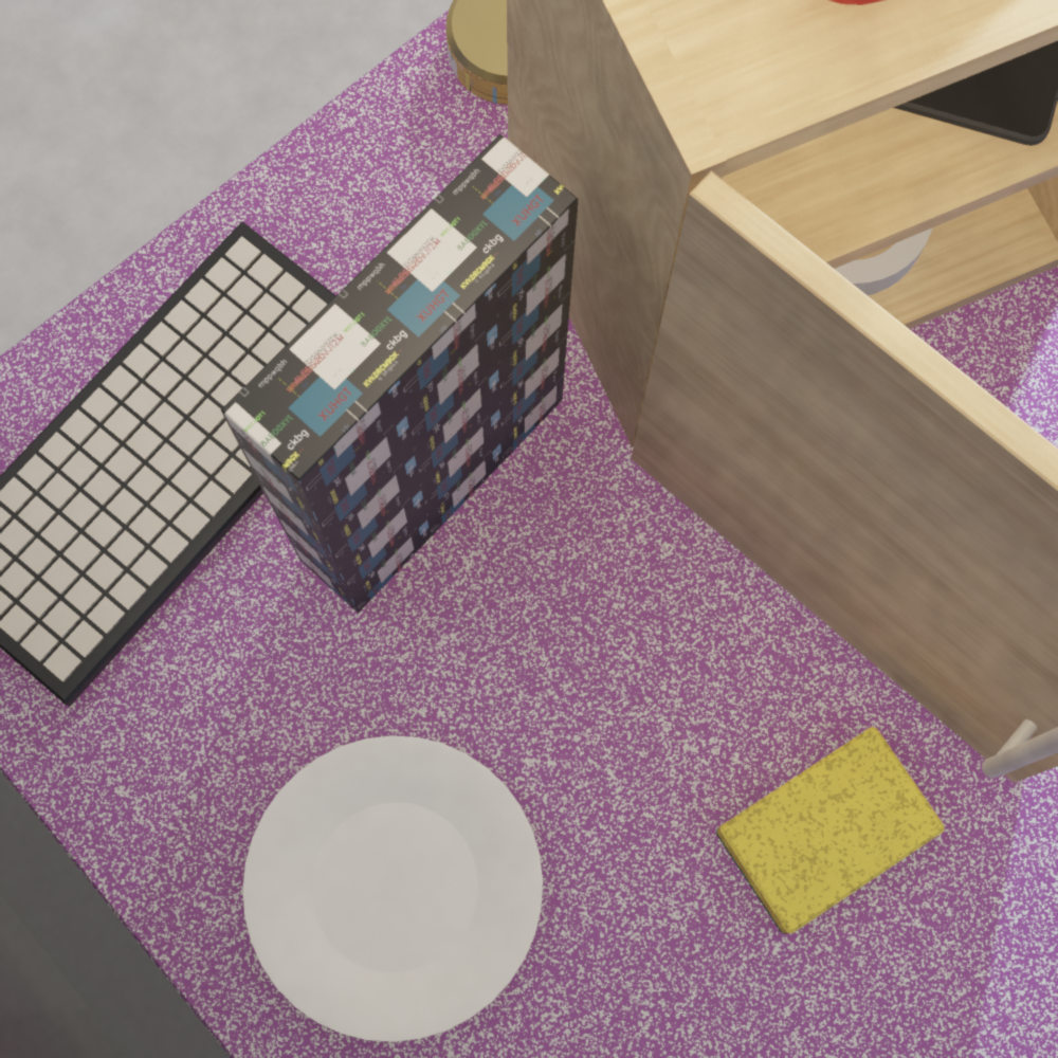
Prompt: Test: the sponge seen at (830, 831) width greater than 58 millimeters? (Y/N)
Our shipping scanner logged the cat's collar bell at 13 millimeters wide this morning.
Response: Y.

